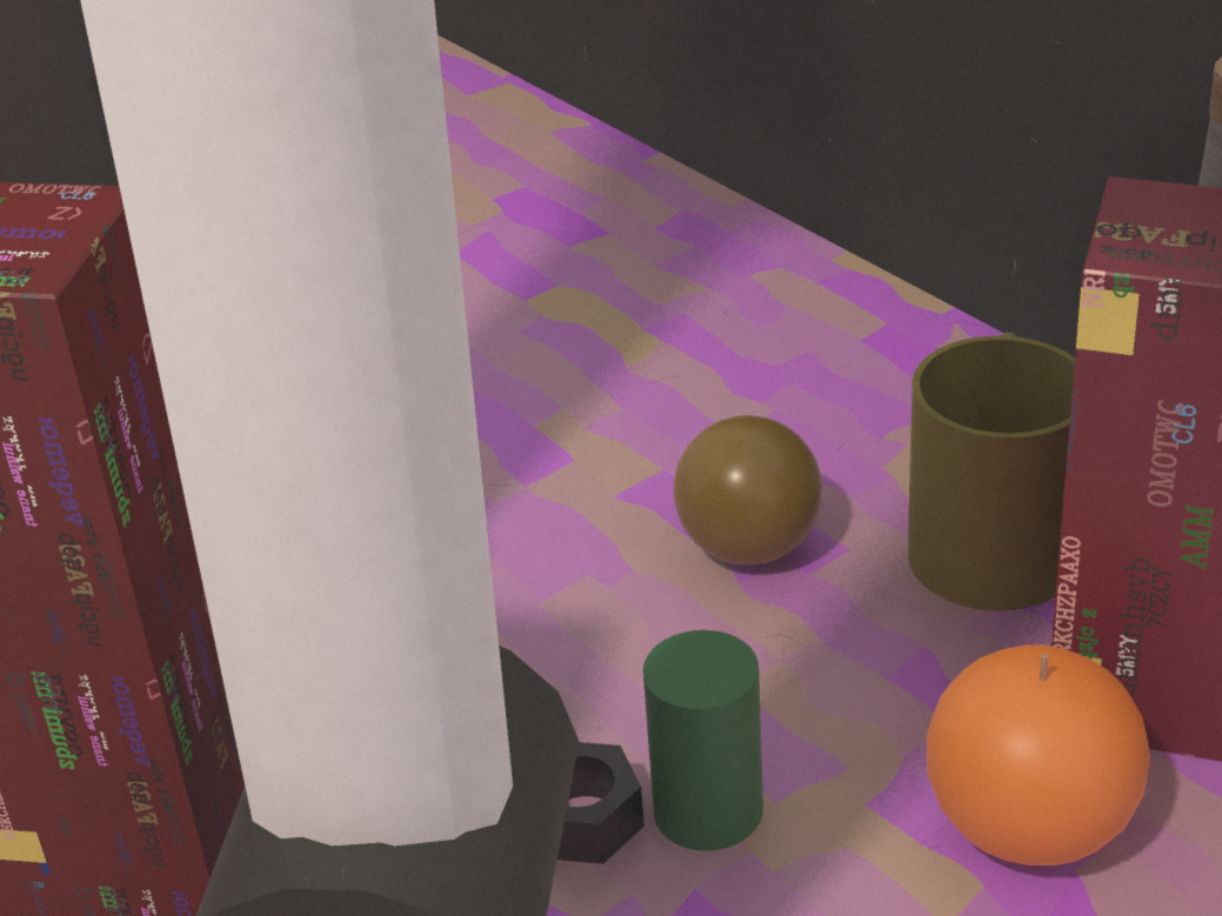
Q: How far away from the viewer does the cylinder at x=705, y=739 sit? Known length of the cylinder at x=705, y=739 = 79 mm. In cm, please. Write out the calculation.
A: True span = 7.9 cm, as given
Endpoints: (700, 630), (706, 850)
Span in the image = √((706 - 700)² + (850 - 630)²) = 220 px
Focal length ≈ 1970 px
Distance from the camera = focal length × true span / span in the image = 1970 × 7.9 / 220 = 70.7 cm
